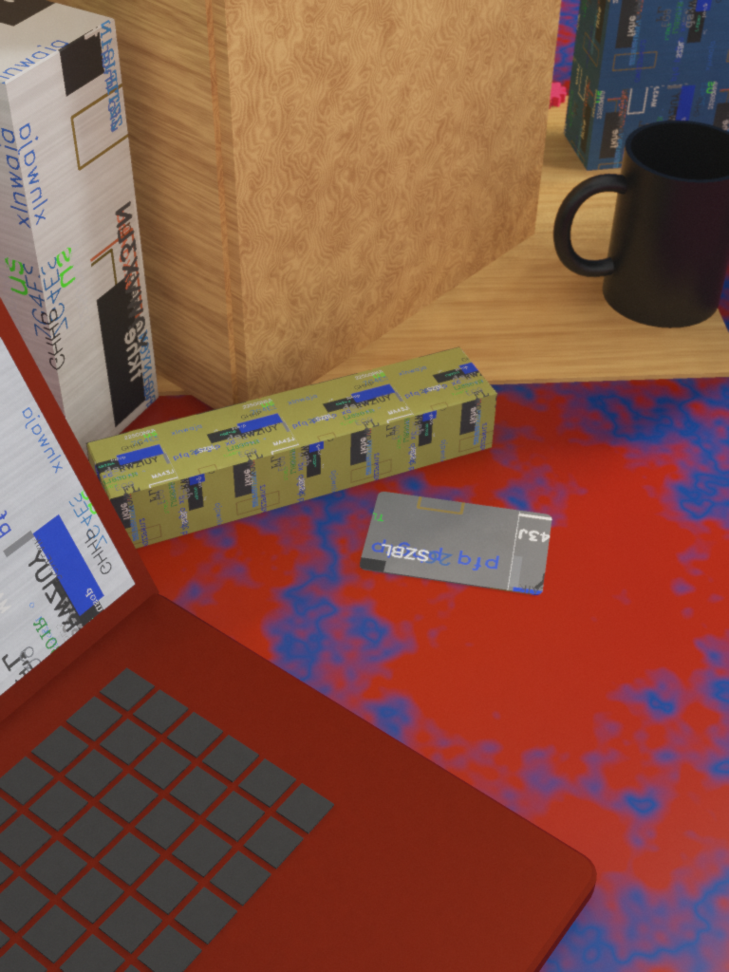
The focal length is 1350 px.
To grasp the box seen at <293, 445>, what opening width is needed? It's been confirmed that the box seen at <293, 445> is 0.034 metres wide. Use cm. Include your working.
Physical span = 3.4 cm (given)
No estimate is needed, so the answer is 3.4 cm.
